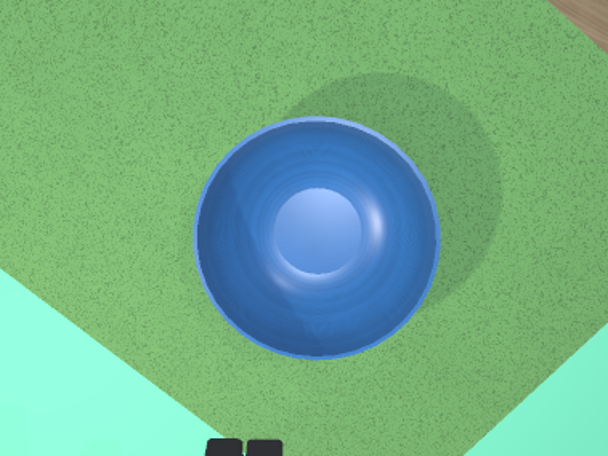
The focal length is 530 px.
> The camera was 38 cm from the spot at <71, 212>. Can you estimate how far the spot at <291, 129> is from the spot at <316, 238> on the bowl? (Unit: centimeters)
8 cm
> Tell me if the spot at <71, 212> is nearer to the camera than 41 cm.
yes
